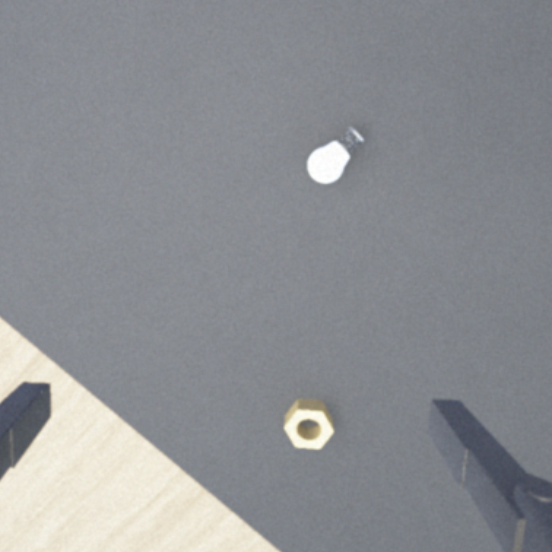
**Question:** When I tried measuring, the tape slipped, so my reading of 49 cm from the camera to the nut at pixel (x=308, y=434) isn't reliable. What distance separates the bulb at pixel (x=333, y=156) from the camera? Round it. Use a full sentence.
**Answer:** The z-distance from the camera to the bulb at pixel (x=333, y=156) is 36 cm.

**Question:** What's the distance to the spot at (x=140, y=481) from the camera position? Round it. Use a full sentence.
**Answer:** The distance from the camera to the spot at (x=140, y=481) is 130 cm.

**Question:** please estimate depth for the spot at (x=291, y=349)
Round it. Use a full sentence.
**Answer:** The distance from the camera to the spot at (x=291, y=349) is 43 cm.

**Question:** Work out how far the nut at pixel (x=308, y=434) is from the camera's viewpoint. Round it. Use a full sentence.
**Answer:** The camera depth at the nut at pixel (x=308, y=434) is 45 cm.

